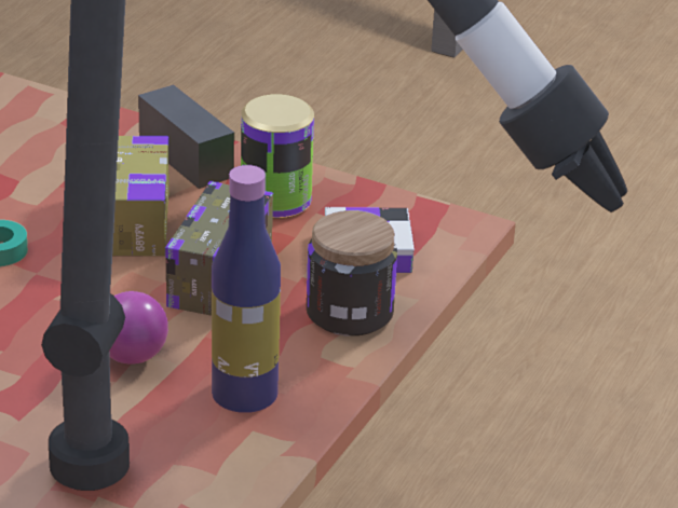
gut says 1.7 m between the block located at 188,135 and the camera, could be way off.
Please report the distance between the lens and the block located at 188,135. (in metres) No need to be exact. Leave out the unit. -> 2.1
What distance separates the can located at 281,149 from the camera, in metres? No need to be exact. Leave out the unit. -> 2
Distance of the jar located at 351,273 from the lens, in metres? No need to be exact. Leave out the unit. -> 1.9
